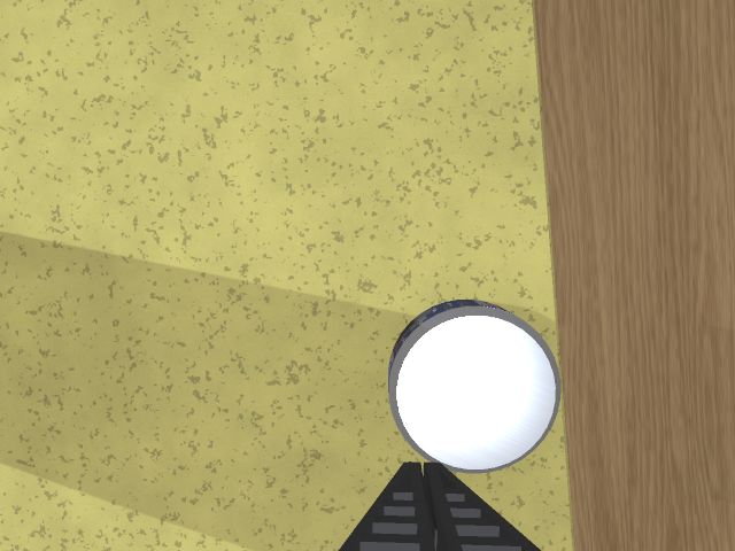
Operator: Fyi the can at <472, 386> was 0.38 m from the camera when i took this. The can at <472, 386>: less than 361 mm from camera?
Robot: No.
